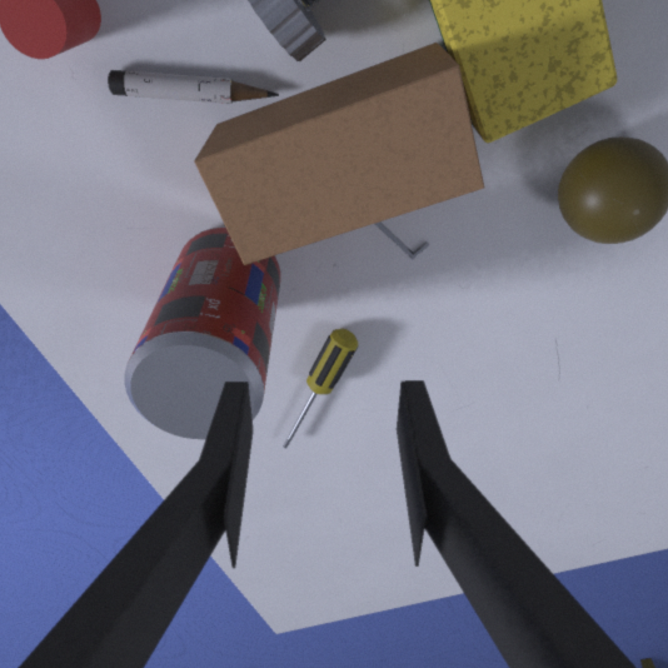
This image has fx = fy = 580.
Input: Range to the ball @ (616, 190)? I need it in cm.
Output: 29.2 cm.
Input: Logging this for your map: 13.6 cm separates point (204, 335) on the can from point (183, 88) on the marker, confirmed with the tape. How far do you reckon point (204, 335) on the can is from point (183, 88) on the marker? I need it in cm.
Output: 13.6 cm.
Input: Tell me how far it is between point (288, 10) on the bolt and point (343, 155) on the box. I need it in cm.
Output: 6.5 cm.
